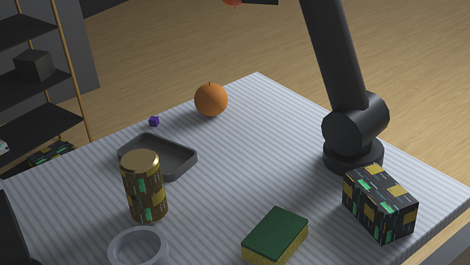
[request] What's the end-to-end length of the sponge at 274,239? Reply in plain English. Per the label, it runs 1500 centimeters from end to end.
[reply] It looks closer to 10.8 centimeters, so I'd double-check that 1500 centimeters.
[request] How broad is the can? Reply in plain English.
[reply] Maybe 6.4 centimeters.
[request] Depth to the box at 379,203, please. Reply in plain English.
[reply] It's about 82.8 centimeters away.
